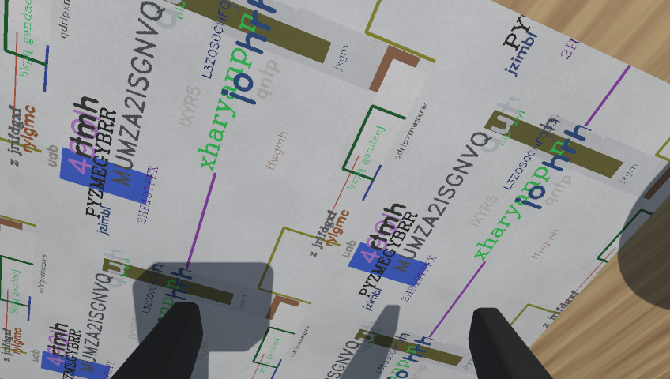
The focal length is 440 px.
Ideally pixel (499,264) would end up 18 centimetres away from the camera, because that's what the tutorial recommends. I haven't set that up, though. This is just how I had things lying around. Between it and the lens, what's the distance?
16.2 centimetres
